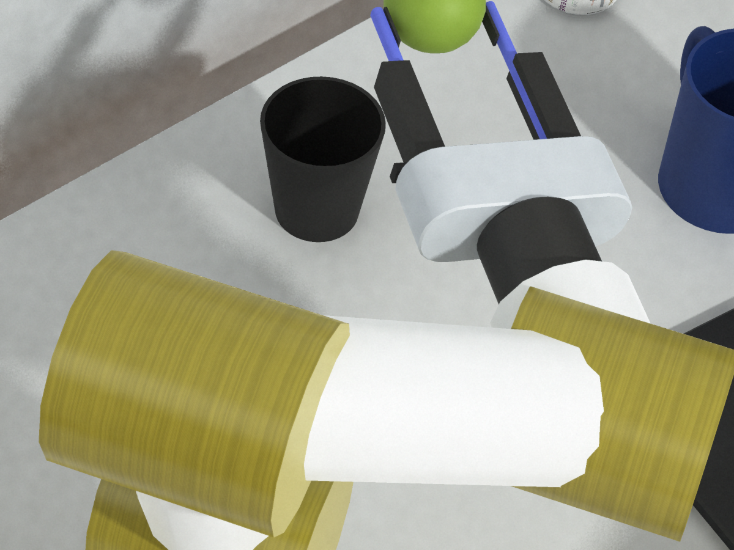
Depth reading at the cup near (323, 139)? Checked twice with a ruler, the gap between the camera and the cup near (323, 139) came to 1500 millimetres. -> 1500 millimetres
